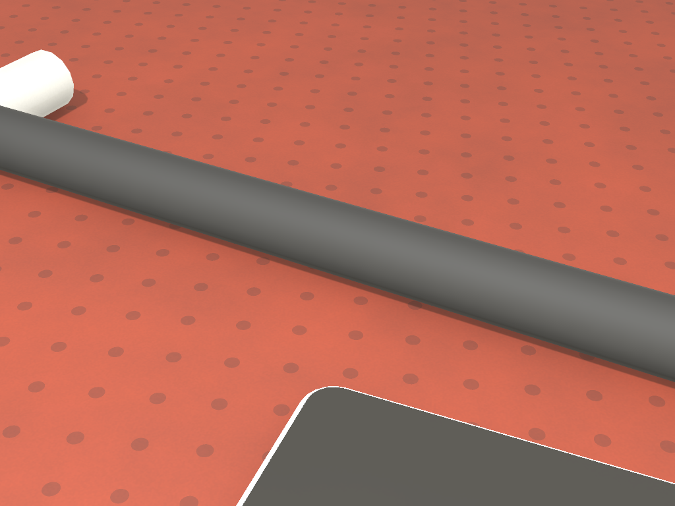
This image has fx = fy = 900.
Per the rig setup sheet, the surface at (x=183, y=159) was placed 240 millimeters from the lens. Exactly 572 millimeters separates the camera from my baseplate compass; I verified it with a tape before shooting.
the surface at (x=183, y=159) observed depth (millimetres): 240
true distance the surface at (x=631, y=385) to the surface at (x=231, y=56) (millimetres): 209
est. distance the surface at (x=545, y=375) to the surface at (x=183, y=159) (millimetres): 109
